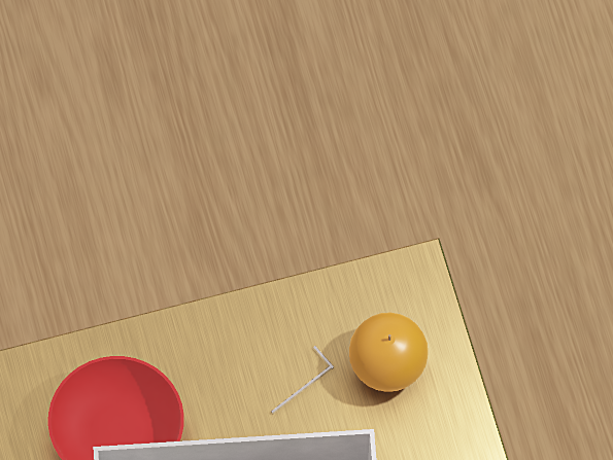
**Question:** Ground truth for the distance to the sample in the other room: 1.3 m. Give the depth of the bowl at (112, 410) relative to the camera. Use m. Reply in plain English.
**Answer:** The camera is 4.24 m from the bowl at (112, 410).

